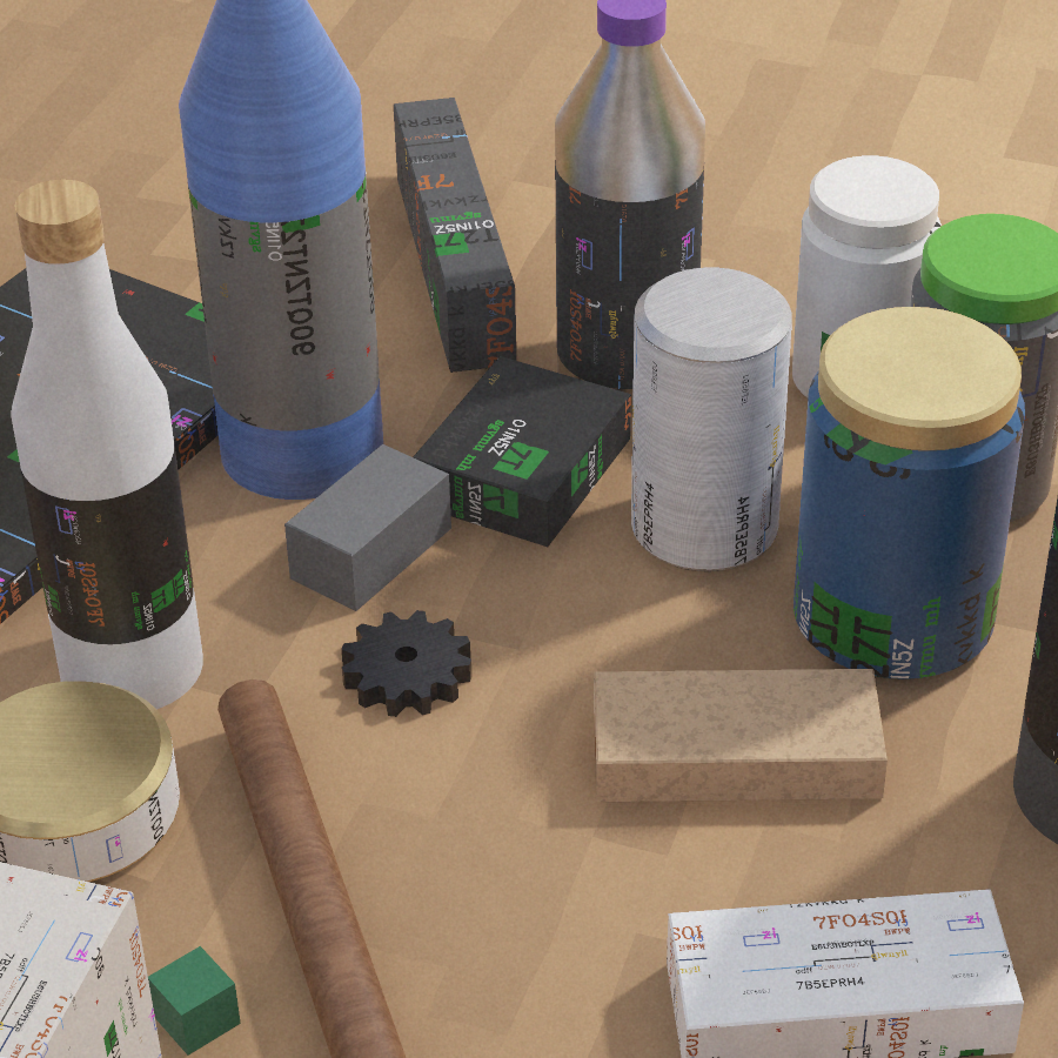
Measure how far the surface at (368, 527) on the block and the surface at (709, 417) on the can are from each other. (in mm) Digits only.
155
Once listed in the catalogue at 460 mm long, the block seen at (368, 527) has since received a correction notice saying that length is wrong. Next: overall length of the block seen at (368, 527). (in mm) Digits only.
78
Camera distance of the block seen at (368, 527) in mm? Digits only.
1074
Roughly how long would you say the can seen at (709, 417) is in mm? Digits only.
133
